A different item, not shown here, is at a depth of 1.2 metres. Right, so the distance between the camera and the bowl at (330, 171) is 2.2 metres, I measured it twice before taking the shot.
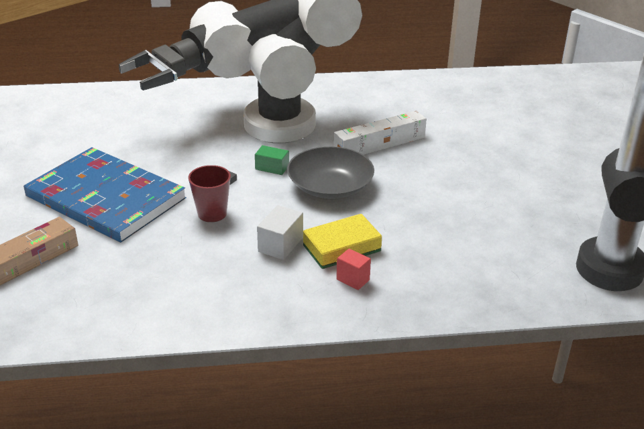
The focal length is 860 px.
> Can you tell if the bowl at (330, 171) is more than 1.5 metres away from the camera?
yep
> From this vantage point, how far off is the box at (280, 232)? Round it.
1.9 metres
